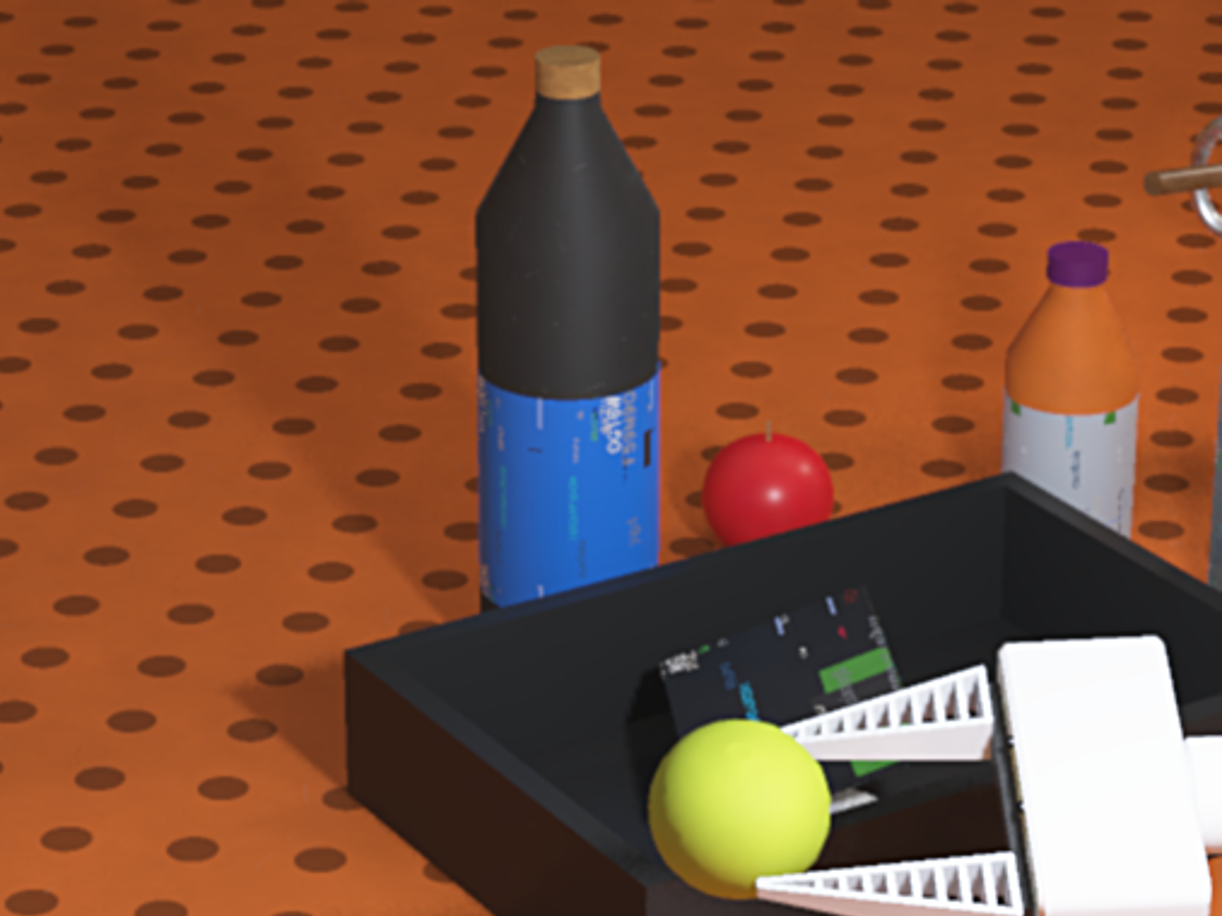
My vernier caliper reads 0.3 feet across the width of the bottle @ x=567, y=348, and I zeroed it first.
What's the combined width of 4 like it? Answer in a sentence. Going by the figure you gave, it's 1.2 feet.
